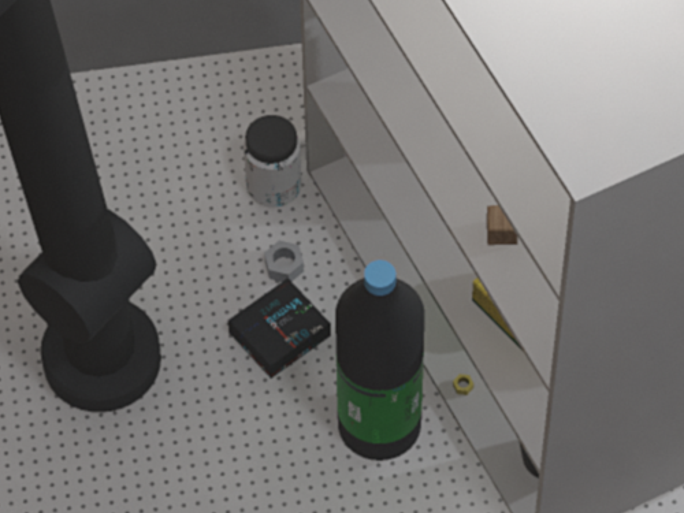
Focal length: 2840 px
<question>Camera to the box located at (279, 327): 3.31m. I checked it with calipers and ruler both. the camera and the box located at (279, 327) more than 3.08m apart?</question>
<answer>yes</answer>
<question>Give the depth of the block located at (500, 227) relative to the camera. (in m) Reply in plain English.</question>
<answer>2.93m from the camera.</answer>
